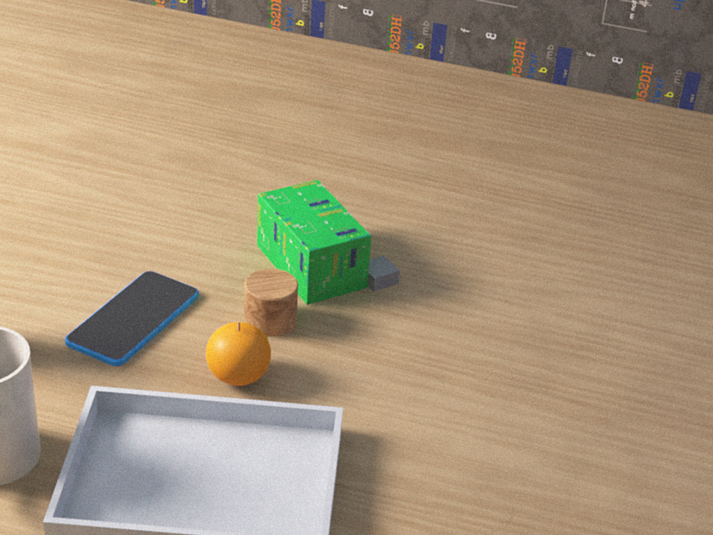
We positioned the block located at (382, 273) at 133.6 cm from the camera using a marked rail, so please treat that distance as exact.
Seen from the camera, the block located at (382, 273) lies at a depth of 133.6 cm.
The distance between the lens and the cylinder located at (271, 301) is 124 cm.
